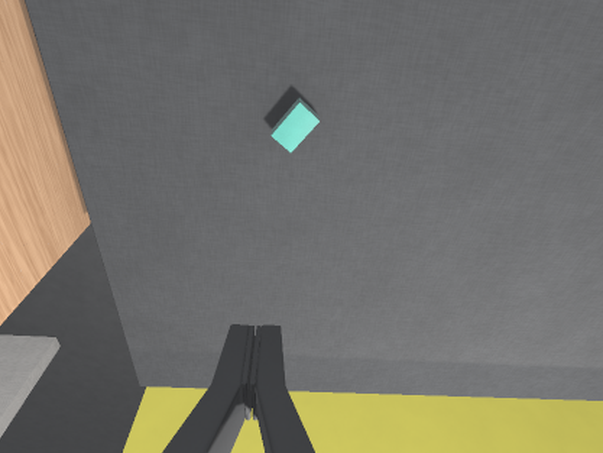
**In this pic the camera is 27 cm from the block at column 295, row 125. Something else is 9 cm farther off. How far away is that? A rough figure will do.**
36 cm

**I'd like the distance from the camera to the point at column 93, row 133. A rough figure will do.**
29 cm

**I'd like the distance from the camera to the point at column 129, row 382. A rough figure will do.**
181 cm

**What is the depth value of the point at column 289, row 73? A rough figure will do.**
27 cm

